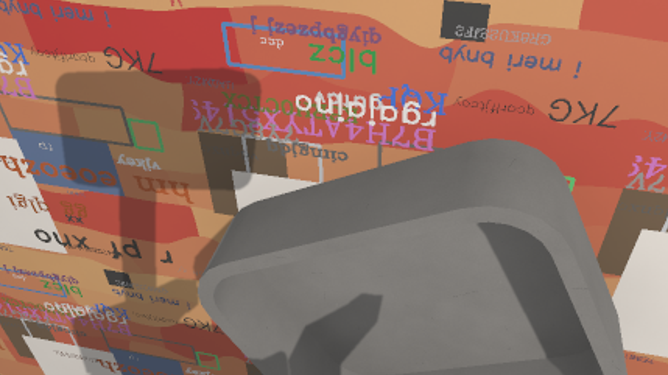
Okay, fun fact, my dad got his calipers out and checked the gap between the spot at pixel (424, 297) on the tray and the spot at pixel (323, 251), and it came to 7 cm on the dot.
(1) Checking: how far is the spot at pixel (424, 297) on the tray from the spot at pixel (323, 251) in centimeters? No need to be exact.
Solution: 7
